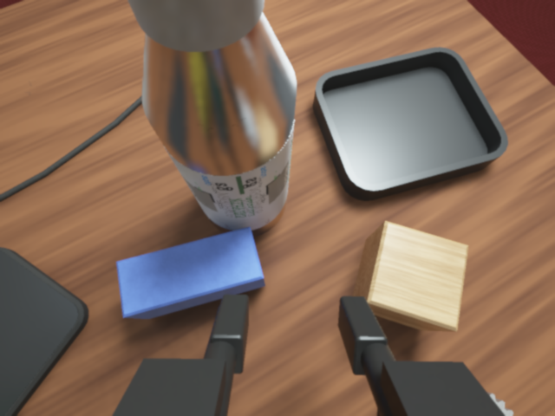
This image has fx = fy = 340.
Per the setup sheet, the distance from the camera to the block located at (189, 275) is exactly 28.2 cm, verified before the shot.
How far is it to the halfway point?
That would be 14.1 cm.
